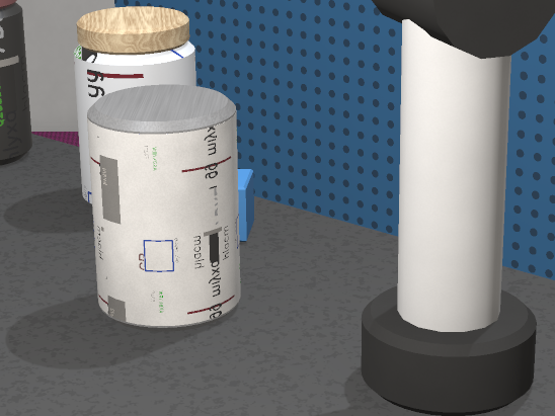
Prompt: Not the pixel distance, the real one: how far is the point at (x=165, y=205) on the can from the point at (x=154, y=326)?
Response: about 0.065 m

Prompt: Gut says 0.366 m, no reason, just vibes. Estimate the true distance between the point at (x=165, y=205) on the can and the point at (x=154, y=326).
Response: about 0.065 m

